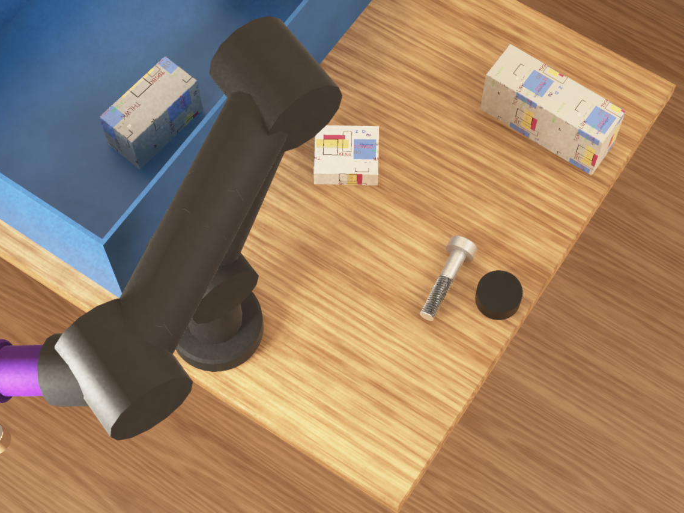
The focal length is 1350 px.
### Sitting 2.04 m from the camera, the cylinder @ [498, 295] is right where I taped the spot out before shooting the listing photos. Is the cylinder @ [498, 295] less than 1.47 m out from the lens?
No.

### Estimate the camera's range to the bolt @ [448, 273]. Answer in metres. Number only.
2.05

